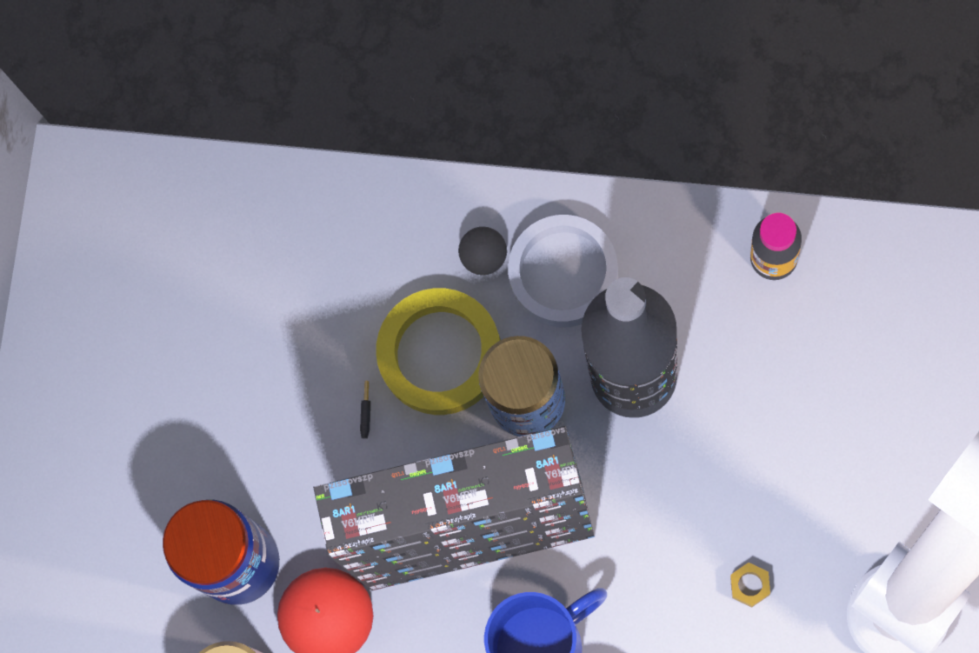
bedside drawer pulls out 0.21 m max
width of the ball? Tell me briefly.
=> Edge to edge, the ball spans 0.04 m.
